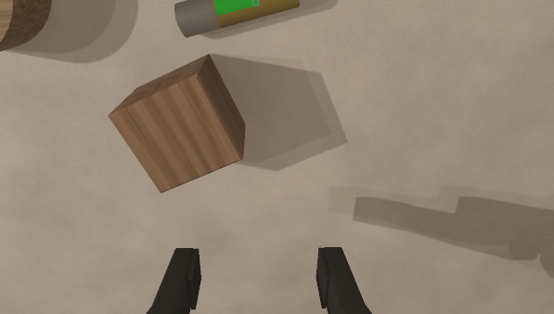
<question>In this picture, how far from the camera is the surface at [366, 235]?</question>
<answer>21.6 cm</answer>
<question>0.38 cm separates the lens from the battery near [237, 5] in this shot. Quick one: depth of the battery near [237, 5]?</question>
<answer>0.38 cm can't be right. It looks like about 14 cm.</answer>
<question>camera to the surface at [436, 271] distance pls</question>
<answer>23.2 cm</answer>
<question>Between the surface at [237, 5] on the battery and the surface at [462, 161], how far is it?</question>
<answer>14.2 cm</answer>
